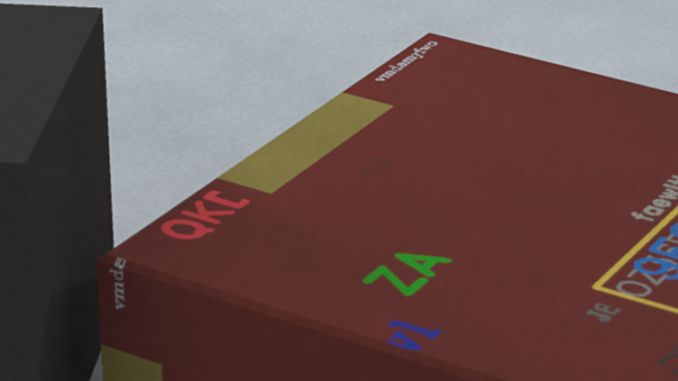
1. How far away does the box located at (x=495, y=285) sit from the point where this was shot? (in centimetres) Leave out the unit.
29.2
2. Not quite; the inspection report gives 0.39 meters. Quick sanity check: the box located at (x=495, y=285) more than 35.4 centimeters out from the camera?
Yes.
